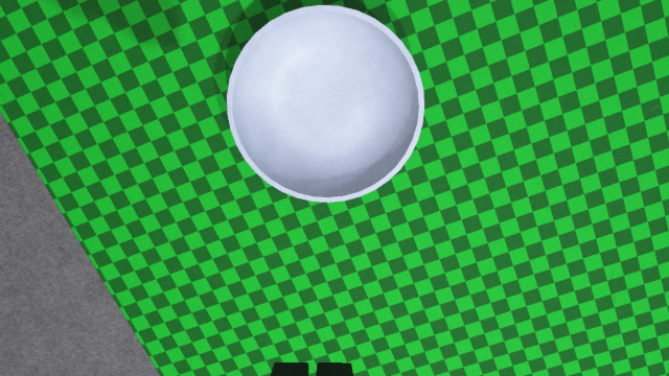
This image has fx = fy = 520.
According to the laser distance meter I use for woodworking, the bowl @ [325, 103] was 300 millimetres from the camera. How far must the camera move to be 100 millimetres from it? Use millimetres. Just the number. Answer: 200
